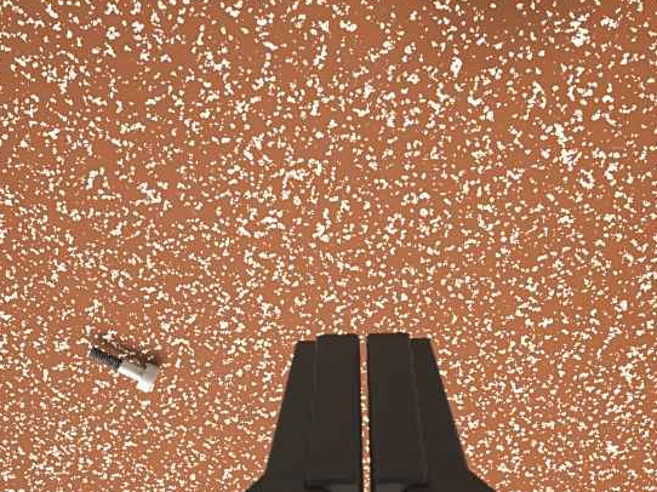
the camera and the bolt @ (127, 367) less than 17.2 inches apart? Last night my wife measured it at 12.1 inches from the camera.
yes
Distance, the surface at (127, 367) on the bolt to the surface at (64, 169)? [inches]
about 3.8 inches
